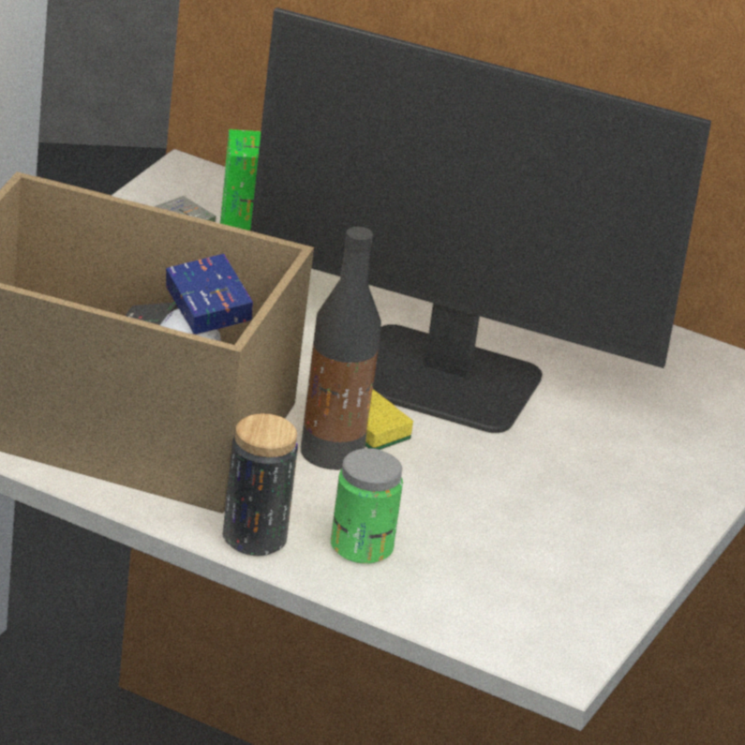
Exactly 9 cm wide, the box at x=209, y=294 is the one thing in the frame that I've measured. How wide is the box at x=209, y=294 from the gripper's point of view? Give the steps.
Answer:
Real size = 9.0 cm (given)
So the width is 9.0 cm.
